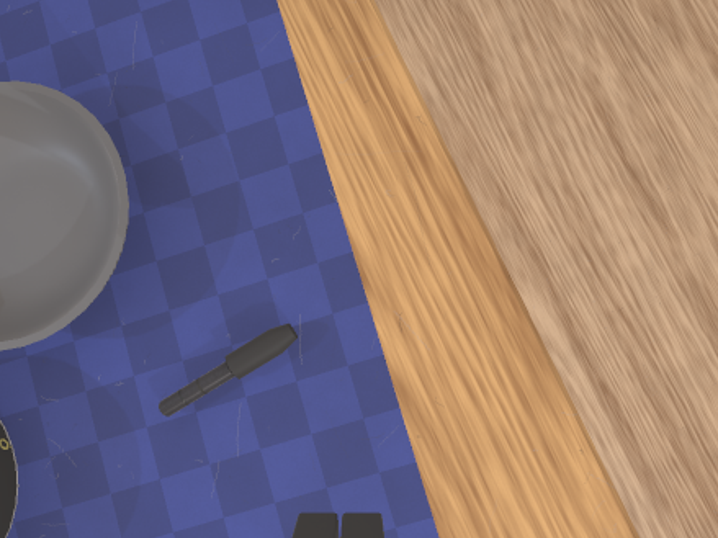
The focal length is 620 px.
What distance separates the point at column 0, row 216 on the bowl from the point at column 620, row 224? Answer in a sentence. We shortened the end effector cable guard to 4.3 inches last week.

A string stretched from the point at column 0, row 216 on the bowl to the point at column 620, row 224 would measure 34.7 inches.

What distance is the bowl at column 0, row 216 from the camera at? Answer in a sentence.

The z-distance from the camera to the bowl at column 0, row 216 is 9.5 inches.

